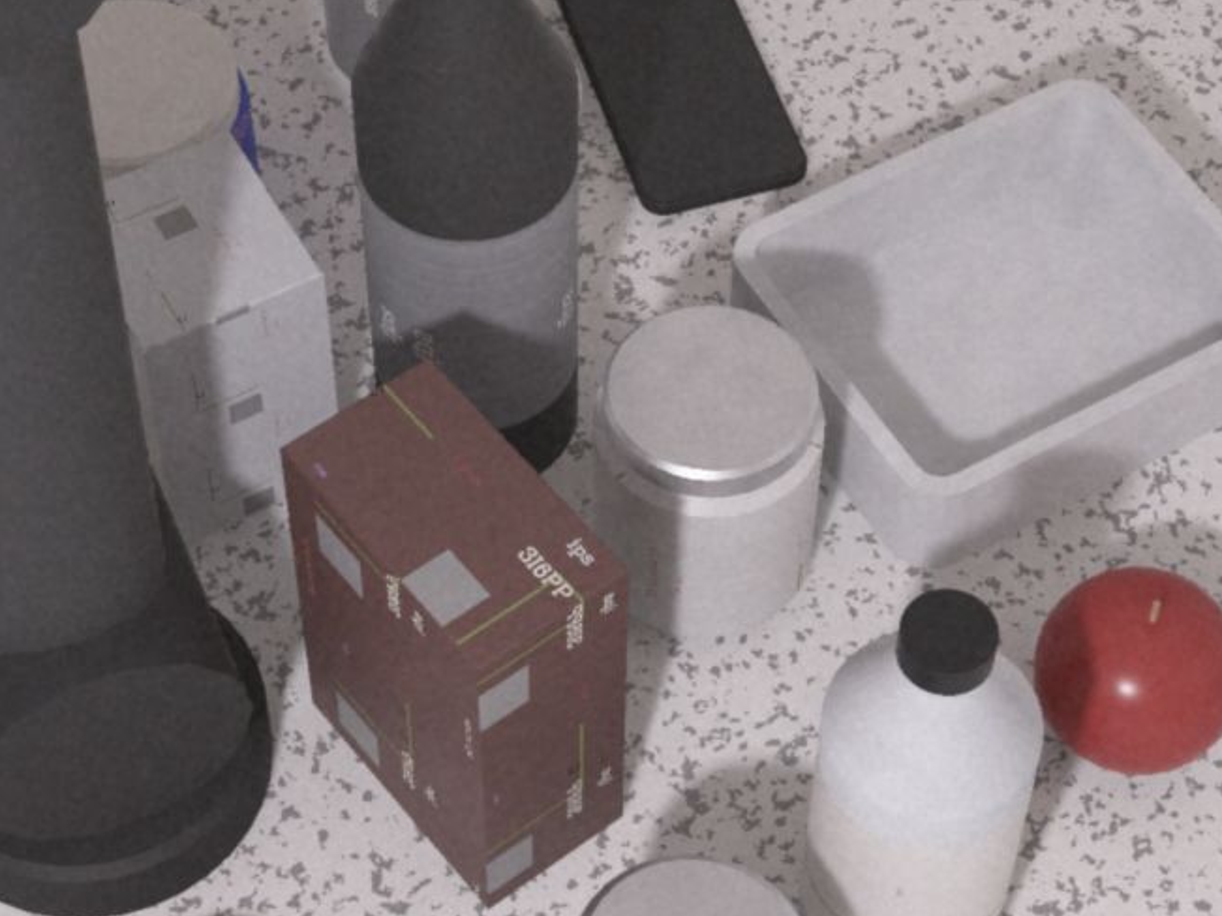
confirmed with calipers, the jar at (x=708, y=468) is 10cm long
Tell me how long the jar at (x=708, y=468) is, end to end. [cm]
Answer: 10cm
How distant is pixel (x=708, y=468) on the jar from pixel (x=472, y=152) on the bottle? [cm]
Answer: about 11cm
